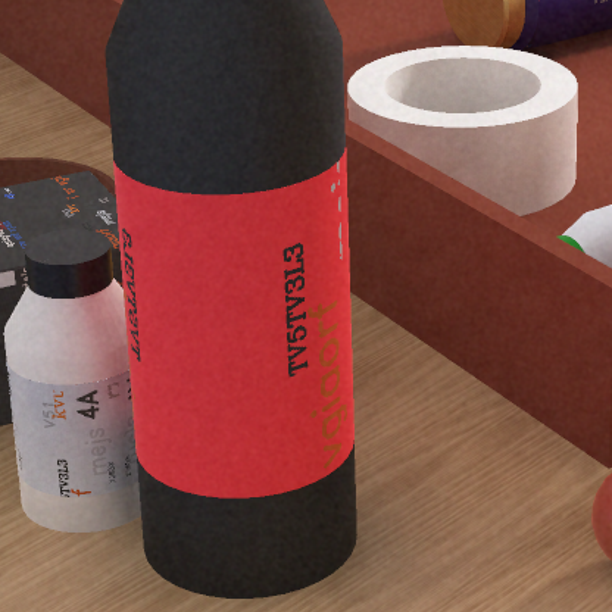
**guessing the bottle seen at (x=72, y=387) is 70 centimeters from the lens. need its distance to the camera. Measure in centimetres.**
I'd estimate 74.2 centimeters.

